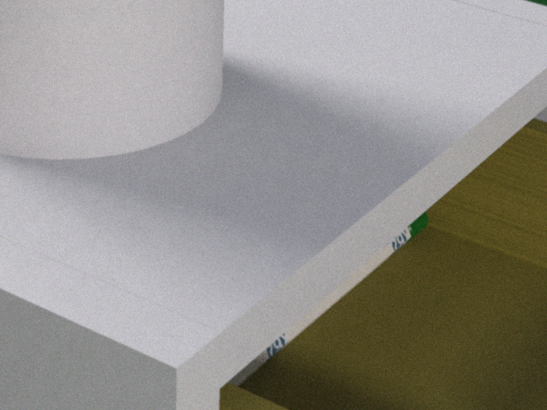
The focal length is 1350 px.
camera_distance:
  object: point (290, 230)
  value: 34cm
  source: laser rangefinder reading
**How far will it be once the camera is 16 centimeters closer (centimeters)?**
18 centimeters.

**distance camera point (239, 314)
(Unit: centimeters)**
Approximately 30.8 centimeters.

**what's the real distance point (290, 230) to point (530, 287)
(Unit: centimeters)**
Approximately 15.7 centimeters.

